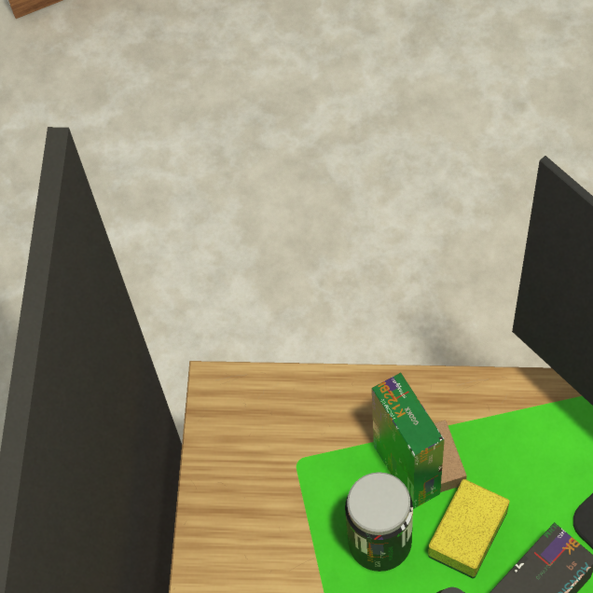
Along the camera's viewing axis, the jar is 1.56 m out.
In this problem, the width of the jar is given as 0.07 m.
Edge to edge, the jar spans 0.07 m.
